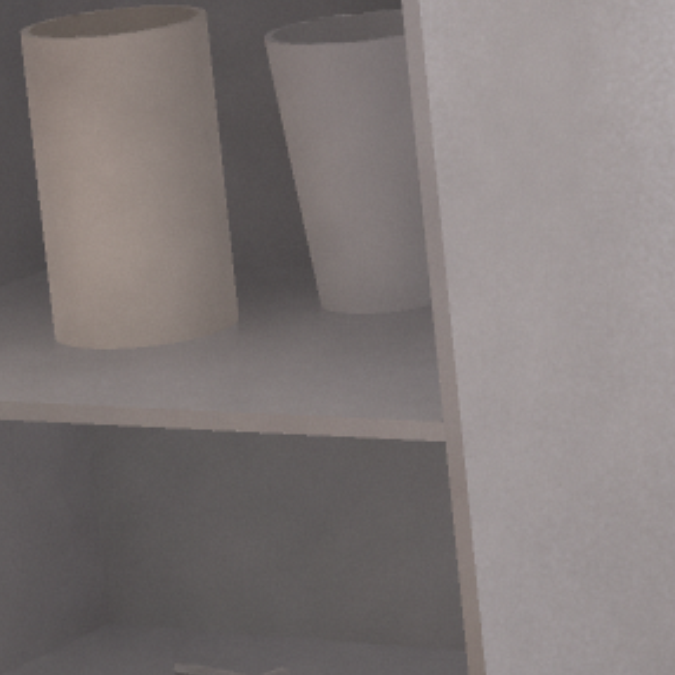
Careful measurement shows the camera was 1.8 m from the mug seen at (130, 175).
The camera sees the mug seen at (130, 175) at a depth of 1.8 m.
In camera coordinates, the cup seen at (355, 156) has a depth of 1.81 m.
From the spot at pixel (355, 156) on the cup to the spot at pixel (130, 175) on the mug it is 0.08 m.
